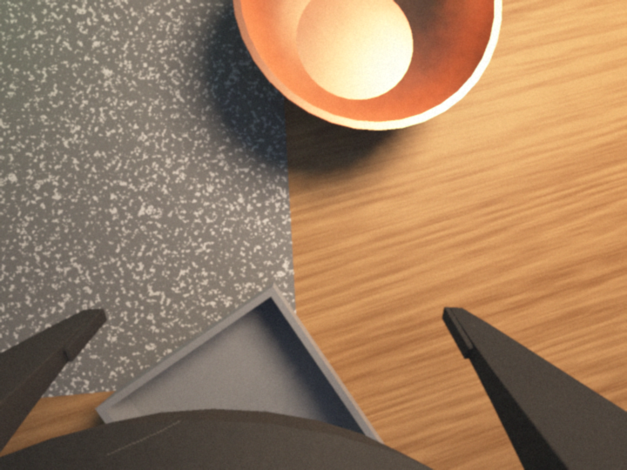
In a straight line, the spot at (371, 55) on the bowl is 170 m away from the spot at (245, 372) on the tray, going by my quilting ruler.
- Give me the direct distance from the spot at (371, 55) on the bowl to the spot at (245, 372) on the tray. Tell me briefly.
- Roughly 167 mm. The 170 m figure must have the wrong number or unit.
